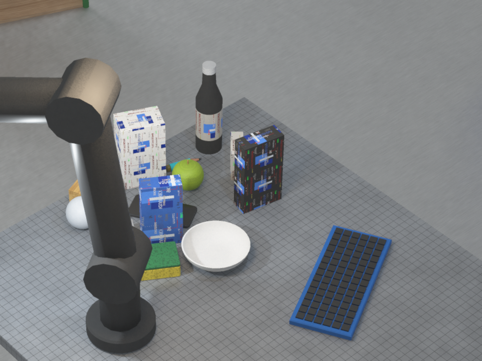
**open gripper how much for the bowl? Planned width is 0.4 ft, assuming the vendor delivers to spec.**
0.5 ft.

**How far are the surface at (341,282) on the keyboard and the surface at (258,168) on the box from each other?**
1 ft.

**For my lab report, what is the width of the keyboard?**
0.4 ft.

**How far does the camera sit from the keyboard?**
10.7 ft.

